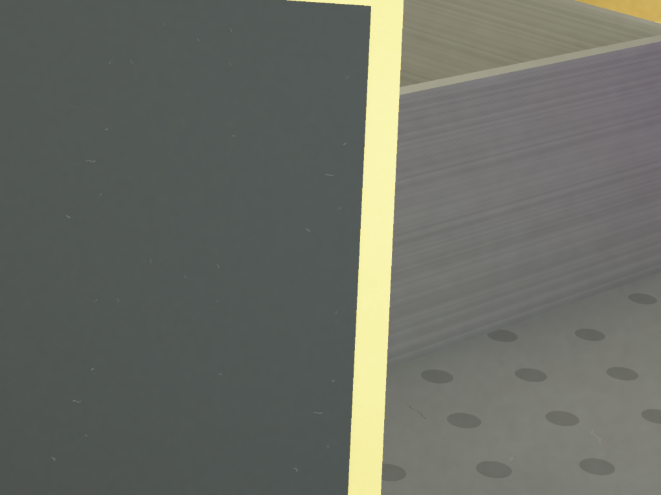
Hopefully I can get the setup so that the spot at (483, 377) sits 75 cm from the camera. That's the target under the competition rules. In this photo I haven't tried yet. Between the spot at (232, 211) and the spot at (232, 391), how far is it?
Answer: 4.9 cm
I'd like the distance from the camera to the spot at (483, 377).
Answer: 75.2 cm
